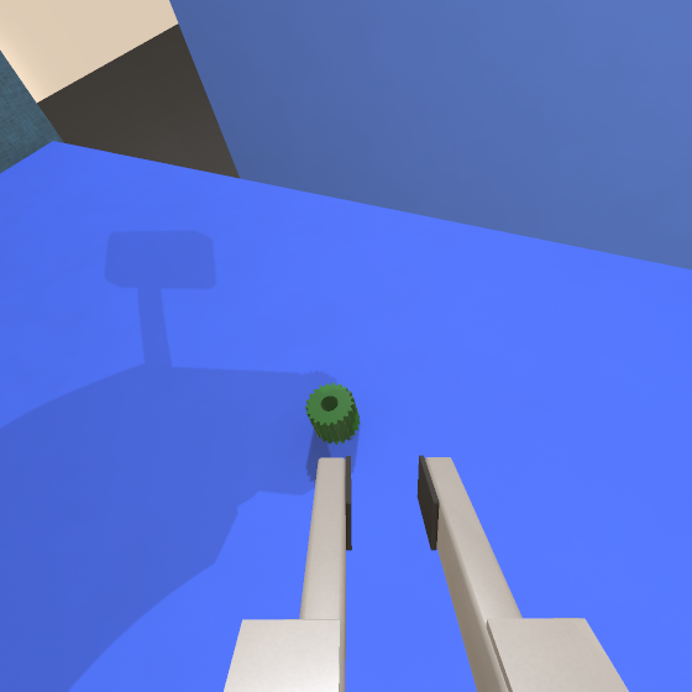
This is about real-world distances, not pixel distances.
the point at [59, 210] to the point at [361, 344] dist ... 418 mm
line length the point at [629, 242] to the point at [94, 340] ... 671 mm
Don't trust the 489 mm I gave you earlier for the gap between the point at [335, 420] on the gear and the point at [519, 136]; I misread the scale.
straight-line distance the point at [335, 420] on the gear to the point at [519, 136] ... 534 mm
